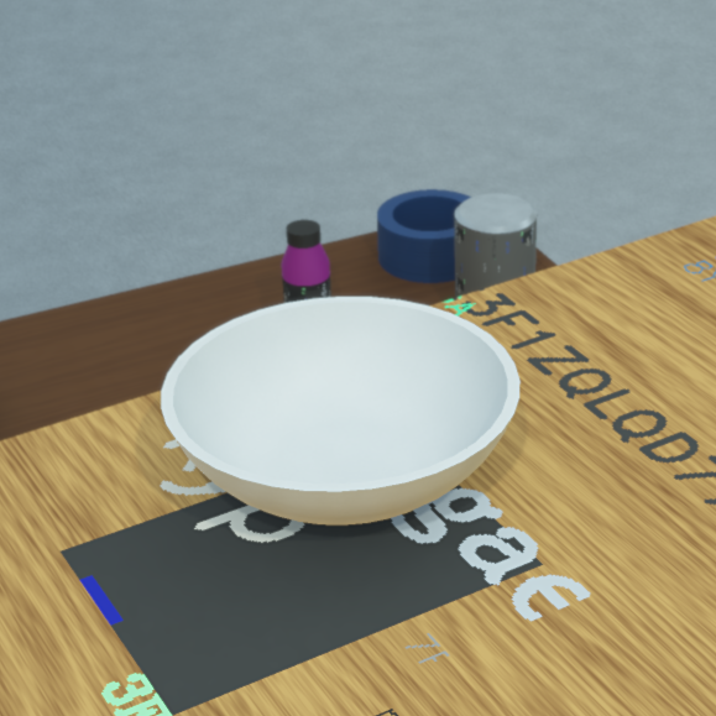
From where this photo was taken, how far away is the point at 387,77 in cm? 313.3 centimeters.
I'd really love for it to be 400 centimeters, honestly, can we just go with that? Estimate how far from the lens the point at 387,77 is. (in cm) 313.3 centimeters.
